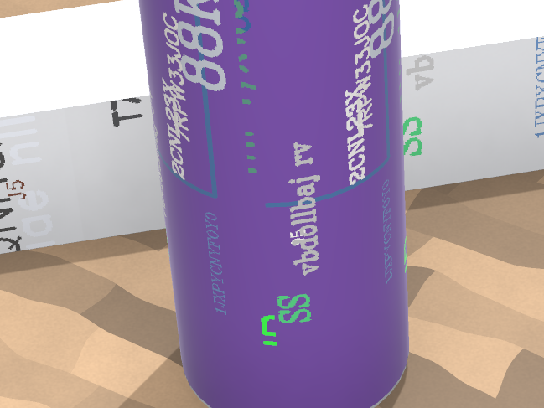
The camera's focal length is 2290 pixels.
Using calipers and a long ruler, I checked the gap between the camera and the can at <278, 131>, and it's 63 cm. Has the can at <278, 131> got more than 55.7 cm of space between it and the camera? Yes.
